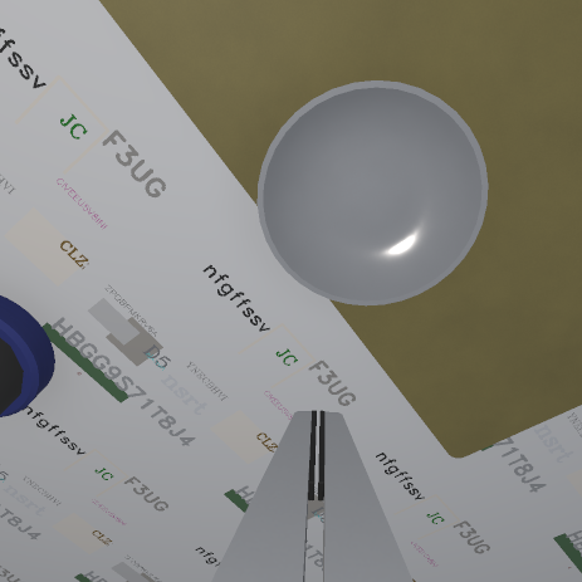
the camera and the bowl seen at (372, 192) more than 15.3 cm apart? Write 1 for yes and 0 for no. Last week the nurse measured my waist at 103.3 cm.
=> 1
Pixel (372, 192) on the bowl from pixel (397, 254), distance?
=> 3.8 cm.
